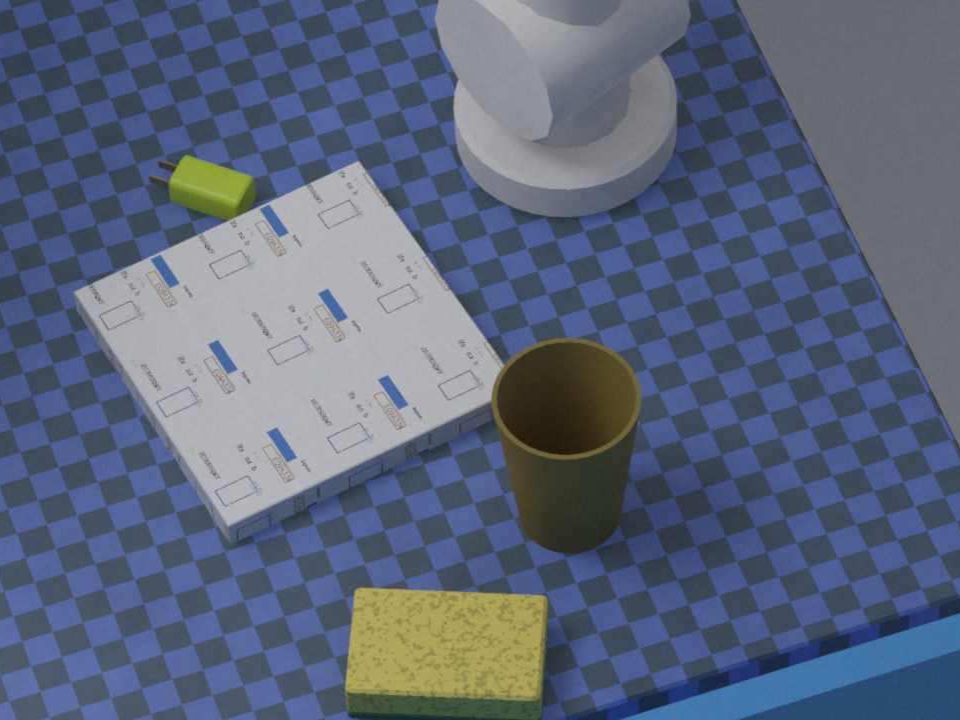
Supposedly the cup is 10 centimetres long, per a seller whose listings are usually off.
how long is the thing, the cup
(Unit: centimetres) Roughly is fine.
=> Approximately 13 centimetres.
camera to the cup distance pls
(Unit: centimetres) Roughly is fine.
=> The cup sits about 314 centimetres away.
